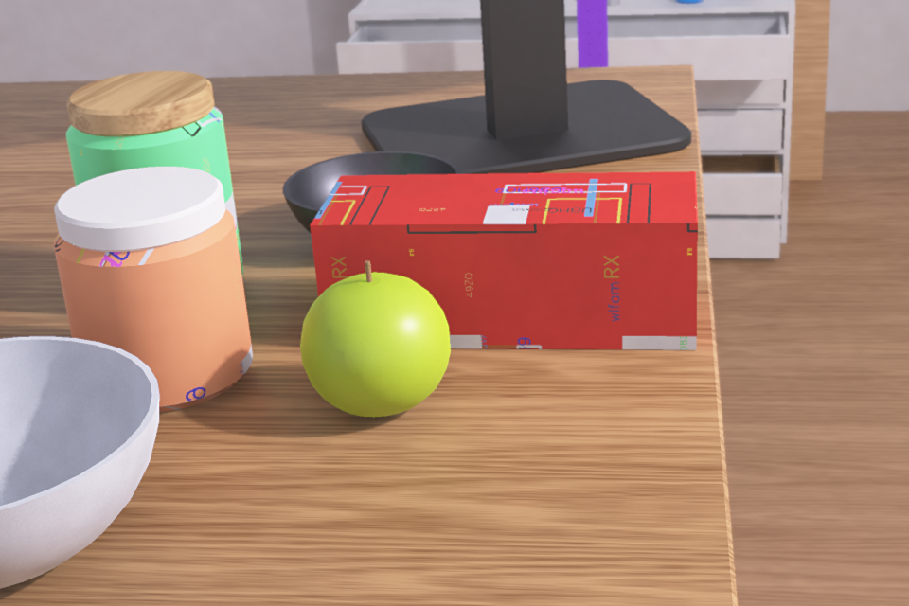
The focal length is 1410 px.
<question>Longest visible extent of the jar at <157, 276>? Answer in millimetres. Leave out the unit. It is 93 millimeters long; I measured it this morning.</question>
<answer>93</answer>
